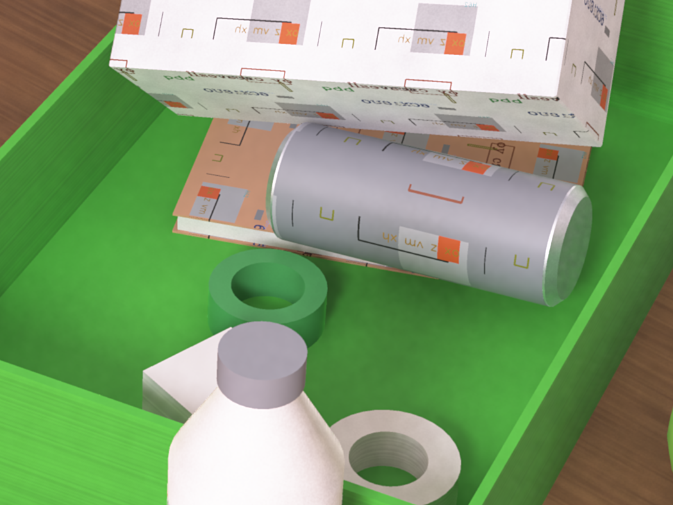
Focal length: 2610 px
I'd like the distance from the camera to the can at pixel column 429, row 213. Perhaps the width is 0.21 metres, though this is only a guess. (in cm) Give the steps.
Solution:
Actual size ≈ 5.2 cm
Endpoints: (413, 272), (442, 153)
Size in the image = √((442 - 413)² + (272 - 153)²) = 122 px
Depth = focal length · actual size / size in the image = 2610 · 5.2 / 122 = 111.2 cm
